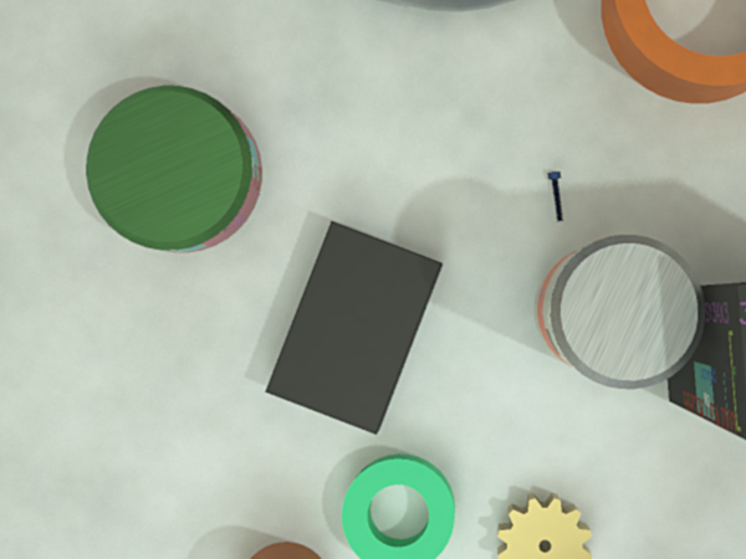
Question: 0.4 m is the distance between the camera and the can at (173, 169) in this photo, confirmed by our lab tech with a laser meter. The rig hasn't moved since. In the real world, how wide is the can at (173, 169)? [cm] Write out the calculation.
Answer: Distance = 40.0 cm, as given
Edges: (86, 168), (261, 168)
Size in the image = 261 − 86 = 175 px
Focal length ≈ 1050 px
True size = distance × size in the image / focal length = 40.0 × 175 / 1050 = 6.7 cm
